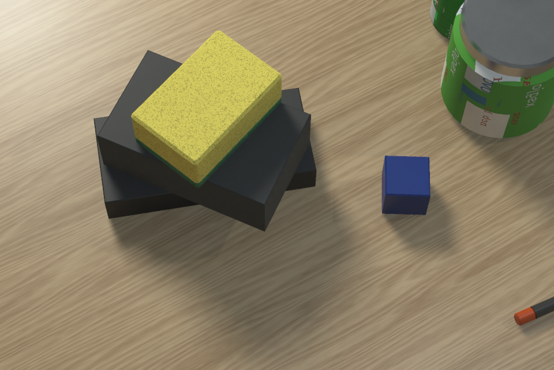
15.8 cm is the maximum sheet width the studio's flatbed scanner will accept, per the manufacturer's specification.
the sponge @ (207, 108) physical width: 6.7 cm
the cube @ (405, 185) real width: 3.5 cm
